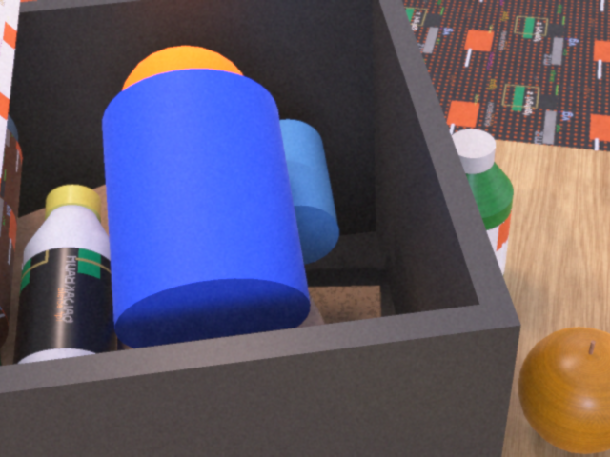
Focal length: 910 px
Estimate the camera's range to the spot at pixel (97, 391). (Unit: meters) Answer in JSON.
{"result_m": 0.347}
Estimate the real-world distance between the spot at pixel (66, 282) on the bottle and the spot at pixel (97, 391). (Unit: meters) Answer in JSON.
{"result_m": 0.114}
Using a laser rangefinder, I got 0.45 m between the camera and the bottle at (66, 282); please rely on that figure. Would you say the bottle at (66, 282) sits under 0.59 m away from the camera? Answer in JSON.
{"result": true}
